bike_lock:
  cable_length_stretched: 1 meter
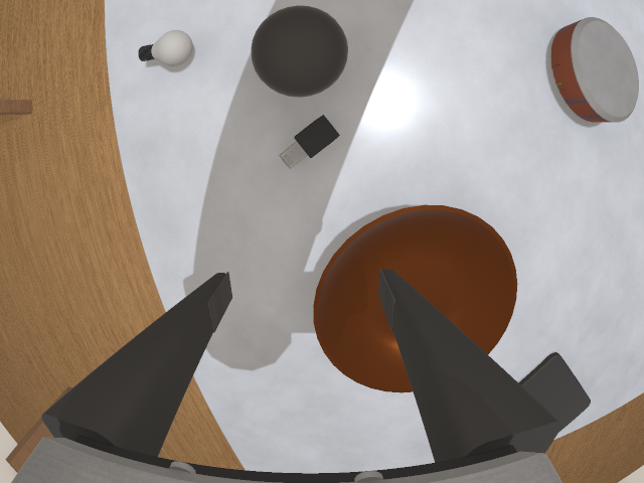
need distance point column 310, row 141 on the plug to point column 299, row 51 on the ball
0.064 meters.
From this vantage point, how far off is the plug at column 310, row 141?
0.195 meters.
